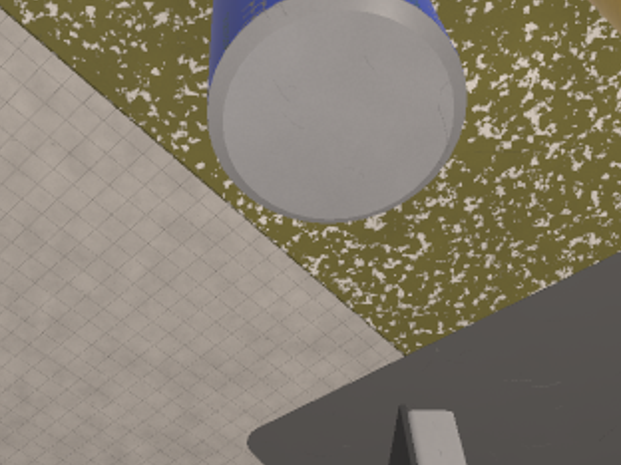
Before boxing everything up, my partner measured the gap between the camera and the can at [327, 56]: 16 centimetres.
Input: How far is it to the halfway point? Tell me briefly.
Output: It works out to 8 centimetres.
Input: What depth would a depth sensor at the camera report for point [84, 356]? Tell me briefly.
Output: The range from the camera to point [84, 356] is 116.9 centimetres.
